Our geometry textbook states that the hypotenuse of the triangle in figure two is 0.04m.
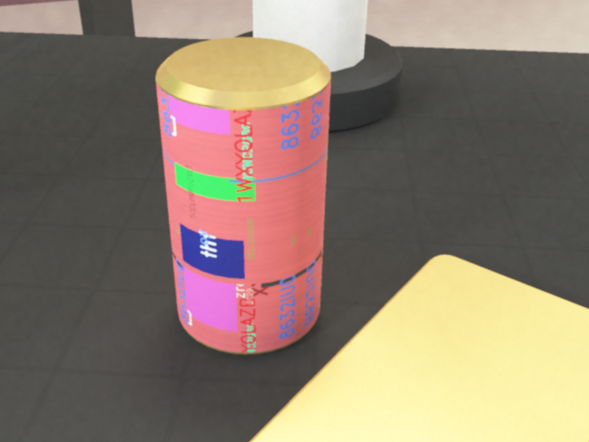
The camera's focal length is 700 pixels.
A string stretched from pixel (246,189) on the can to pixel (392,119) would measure 0.28m.
